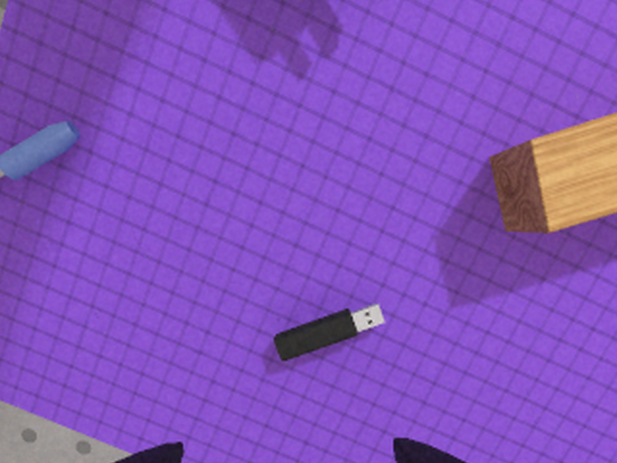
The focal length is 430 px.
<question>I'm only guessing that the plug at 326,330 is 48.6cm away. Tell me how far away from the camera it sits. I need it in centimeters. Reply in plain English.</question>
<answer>The plug at 326,330 sits about 17 centimetres away.</answer>
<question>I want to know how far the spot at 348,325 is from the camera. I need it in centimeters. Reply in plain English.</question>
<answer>About 17 centimetres from the camera.</answer>
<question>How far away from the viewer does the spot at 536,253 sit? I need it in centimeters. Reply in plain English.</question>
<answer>17.8 centimetres.</answer>
